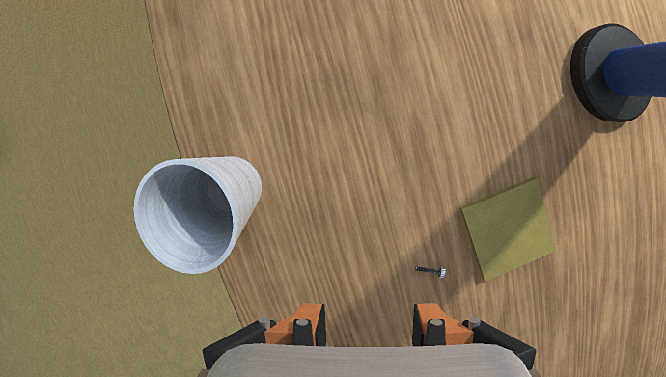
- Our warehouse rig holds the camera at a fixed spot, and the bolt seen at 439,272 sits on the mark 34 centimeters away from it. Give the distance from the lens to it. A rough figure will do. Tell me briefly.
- 34 centimeters.
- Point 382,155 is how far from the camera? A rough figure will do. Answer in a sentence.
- It's 33 centimeters away.
